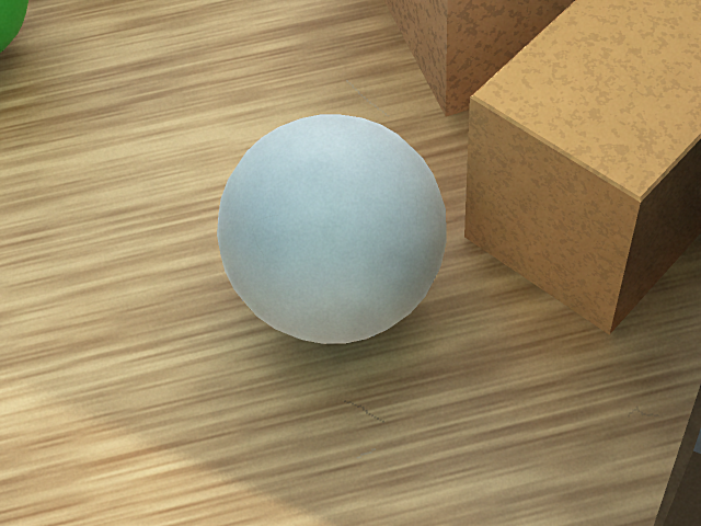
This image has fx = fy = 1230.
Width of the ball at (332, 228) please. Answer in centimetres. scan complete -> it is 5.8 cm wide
5.8
